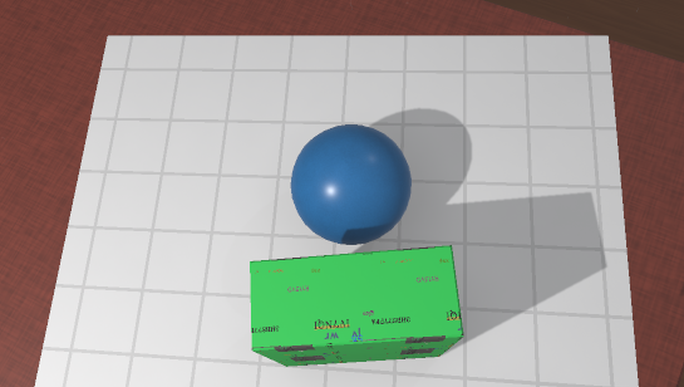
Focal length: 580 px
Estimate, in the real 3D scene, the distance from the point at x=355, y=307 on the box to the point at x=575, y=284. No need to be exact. Approx. 0.16 meters
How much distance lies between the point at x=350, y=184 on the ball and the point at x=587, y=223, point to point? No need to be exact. Approx. 0.15 meters
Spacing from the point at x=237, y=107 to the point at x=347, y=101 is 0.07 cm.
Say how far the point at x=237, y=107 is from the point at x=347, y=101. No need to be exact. About 0.07 meters, going by the photo. Is 0.07 cm a typo?
